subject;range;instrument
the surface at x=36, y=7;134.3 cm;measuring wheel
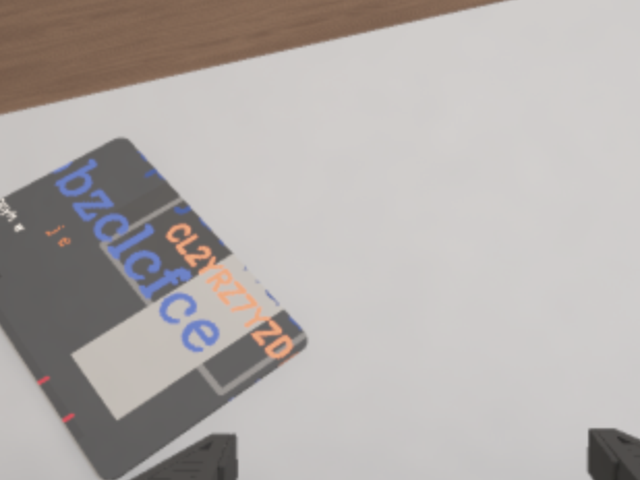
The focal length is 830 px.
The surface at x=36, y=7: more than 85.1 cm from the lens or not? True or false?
true

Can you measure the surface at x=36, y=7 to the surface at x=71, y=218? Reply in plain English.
It comes to 127.6 cm.

